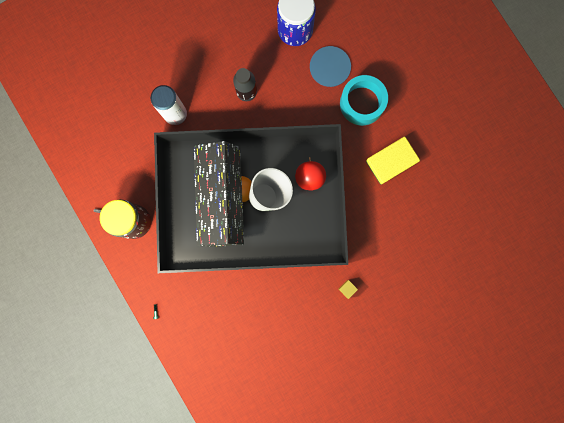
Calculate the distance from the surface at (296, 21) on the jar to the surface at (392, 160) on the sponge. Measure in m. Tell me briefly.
Straight line: 0.364 m.

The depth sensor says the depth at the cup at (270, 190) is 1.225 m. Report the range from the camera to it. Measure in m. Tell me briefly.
1.225 m.

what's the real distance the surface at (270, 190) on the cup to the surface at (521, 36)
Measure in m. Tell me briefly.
I get 1.498 m.

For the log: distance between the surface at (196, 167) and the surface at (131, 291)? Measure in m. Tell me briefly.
It comes to 0.324 m.

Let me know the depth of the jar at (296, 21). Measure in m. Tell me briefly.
It's 1.171 m away.

